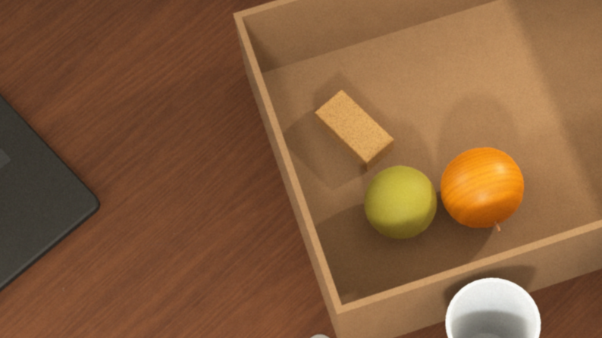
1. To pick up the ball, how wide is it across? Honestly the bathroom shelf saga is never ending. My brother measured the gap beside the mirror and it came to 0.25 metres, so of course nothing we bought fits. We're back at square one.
Approximately 0.06 metres.
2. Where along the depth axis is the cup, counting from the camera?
It's 1.35 metres away.
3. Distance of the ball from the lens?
Around 1.33 metres.
